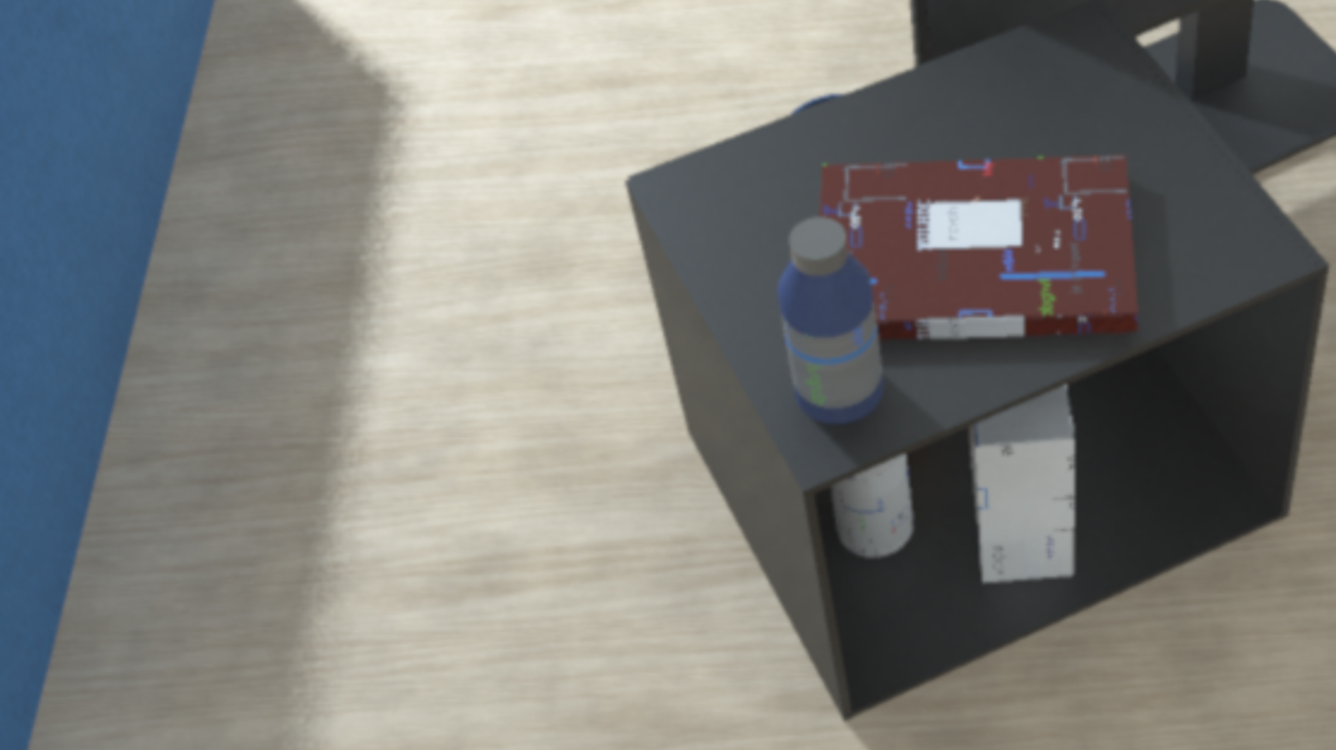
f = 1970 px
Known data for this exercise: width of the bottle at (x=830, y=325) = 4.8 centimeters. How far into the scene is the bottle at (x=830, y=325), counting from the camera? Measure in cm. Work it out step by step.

True span ~ 4.8 cm (your figure)
Opposite edges: (785, 326), (873, 314)
Span in the image = sqrt((873 - 785)**2 + (326 - 314)**2) = 89 px
Distance = focal length * true span / span in the image = 1970 * 4.8 / 89 = 106.2 cm
